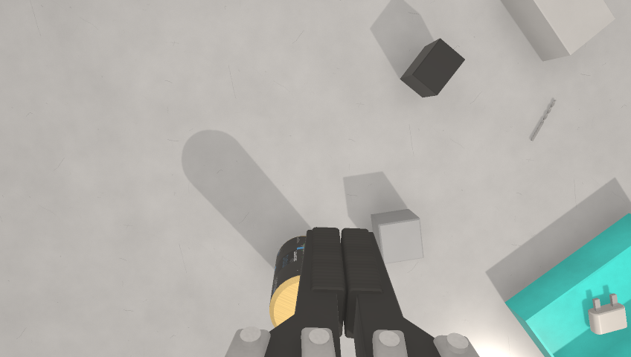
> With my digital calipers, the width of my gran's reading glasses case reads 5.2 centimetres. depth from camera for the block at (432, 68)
38.7 centimetres.
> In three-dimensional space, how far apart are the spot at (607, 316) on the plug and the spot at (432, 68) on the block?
38 centimetres.
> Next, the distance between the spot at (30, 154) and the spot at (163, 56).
18.5 centimetres.
